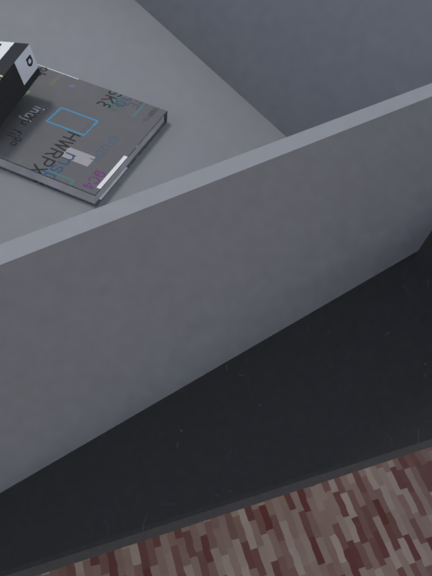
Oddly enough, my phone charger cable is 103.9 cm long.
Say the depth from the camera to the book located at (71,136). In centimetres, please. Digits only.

41.9

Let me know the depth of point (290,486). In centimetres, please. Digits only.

29.8

